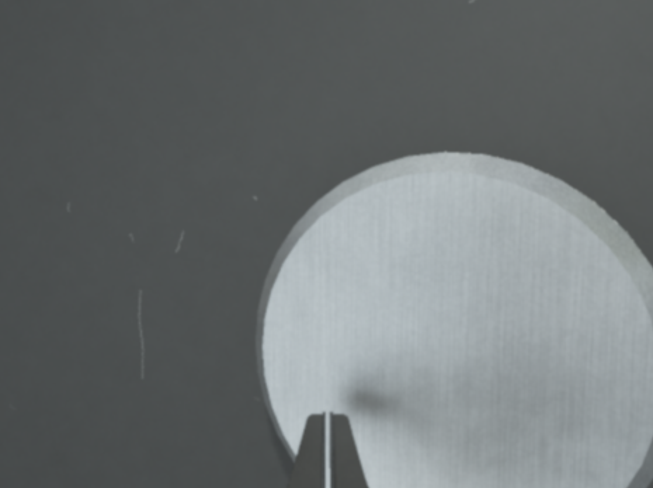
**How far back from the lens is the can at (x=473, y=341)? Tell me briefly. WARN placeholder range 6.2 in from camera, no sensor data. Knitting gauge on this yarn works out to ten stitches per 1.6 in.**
Close to 4.1 in.

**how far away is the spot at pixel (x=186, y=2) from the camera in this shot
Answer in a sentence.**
It's 6.4 in away.

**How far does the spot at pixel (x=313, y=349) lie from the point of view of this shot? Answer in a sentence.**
I'd say 4.6 in.

